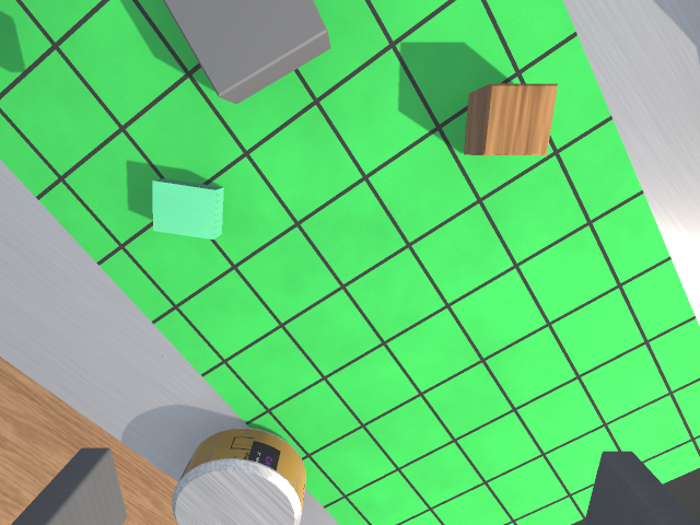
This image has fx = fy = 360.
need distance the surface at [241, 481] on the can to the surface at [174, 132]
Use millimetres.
About 211 mm apart.
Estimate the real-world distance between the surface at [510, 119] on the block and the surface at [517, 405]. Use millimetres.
roughly 190 mm
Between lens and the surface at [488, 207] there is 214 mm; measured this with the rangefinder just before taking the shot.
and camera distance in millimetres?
Depth: 214 mm.
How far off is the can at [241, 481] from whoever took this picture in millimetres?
The depth is 231 mm.
